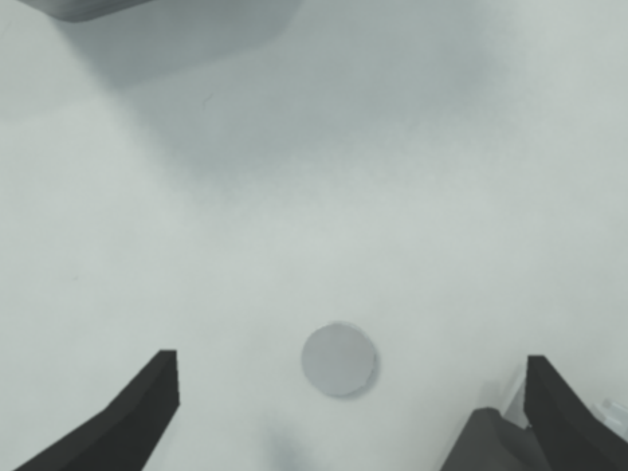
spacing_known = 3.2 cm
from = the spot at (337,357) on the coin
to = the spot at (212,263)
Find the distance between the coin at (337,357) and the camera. 11.5 cm
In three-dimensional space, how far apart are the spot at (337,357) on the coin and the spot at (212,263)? 3.2 cm
